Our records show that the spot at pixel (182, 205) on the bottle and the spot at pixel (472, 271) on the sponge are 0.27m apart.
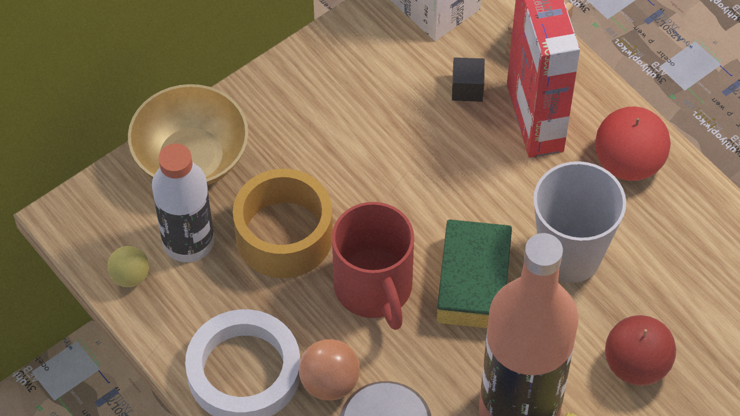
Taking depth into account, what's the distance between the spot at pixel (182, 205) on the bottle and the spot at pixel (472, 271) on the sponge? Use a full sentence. The Euclidean distance from the spot at pixel (182, 205) on the bottle to the spot at pixel (472, 271) on the sponge measures 0.27m.
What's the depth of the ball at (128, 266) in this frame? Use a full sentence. The range from the camera to the ball at (128, 266) is 1.78m.
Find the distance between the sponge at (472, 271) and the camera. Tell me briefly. The camera is separated from the sponge at (472, 271) by 1.78m.
